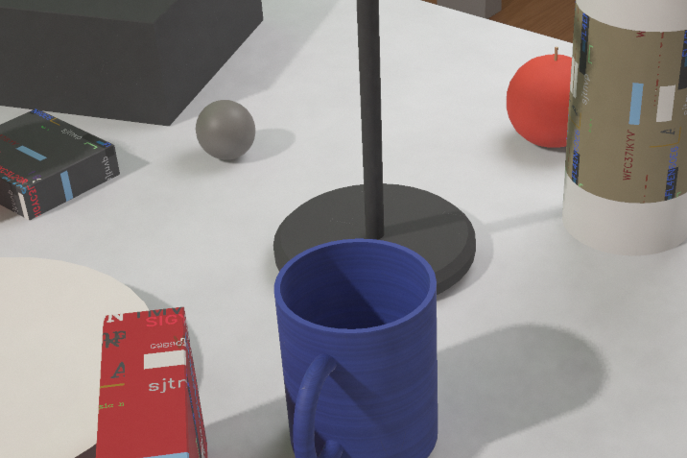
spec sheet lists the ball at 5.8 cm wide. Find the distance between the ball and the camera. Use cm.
120.2 cm
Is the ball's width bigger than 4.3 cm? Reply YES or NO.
YES
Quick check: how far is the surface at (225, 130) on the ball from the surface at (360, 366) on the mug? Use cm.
47.8 cm
